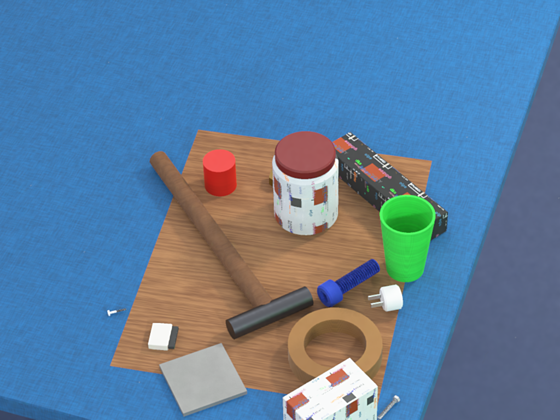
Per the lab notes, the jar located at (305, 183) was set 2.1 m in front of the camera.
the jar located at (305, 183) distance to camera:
2.1 m.
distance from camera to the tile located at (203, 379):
2 m.
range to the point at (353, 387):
1.88 m.
